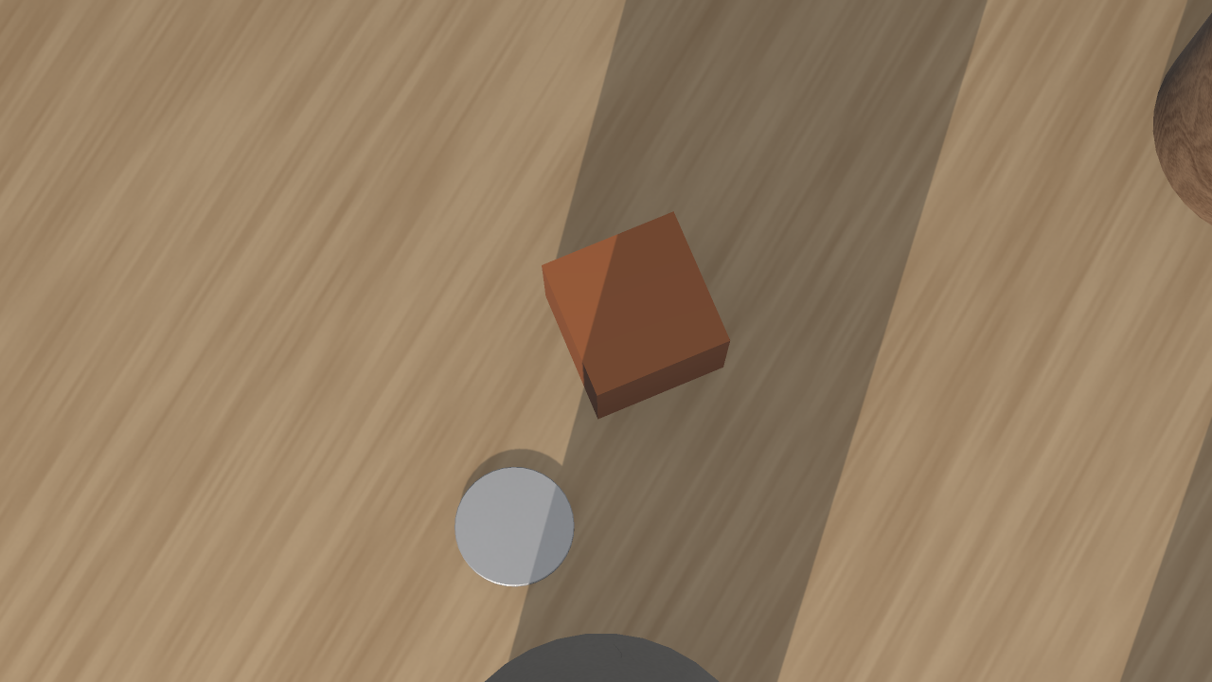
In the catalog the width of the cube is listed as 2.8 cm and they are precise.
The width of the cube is 2.8 cm.
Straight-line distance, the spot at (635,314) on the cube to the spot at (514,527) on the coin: 5 cm.
